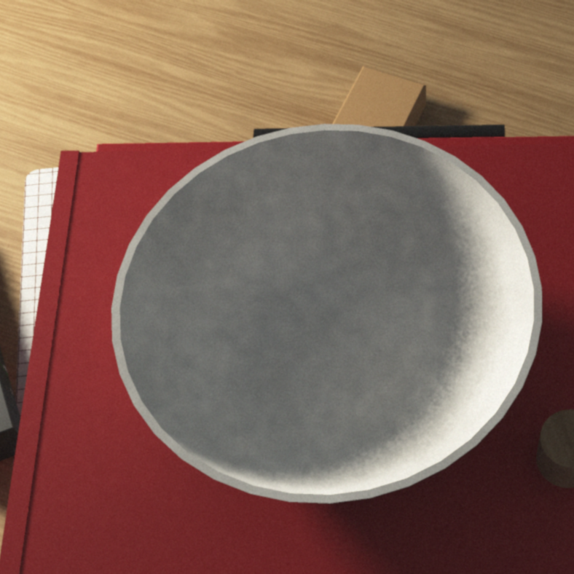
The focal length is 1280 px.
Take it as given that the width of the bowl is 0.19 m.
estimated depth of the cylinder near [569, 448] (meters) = 0.564
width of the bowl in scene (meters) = 0.19
